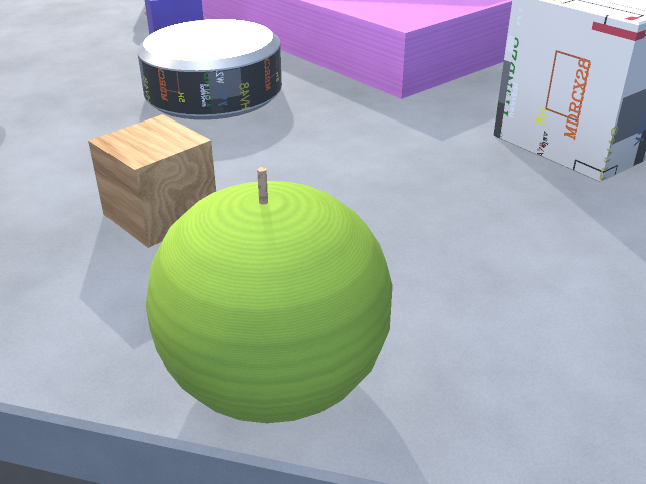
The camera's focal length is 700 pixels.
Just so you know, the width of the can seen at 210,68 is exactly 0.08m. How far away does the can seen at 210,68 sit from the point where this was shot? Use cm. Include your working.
Actual size ≈ 8.0 cm (your figure)
Opposite edges: (141, 75), (280, 63)
Size in the image = sqrt((280 - 141)^2 + (75 - 63)^2) = 140 px
Depth = focal length * actual size / size in the image = 700 * 8.0 / 140 = 40.0 cm
